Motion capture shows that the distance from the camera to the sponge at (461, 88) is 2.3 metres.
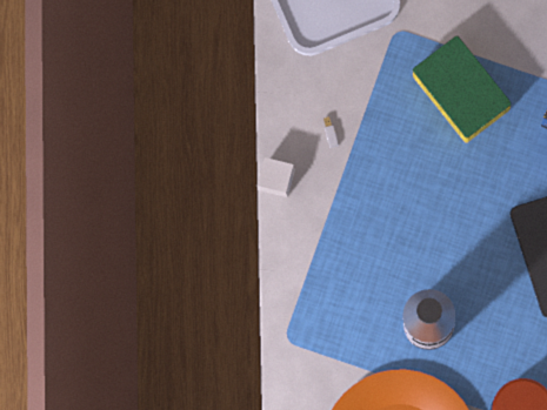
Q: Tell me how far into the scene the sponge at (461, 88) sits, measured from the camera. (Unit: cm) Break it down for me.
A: Distance ≈ 230.0 cm (your figure)
There's nothing to calculate: the depth is 230.0 cm.
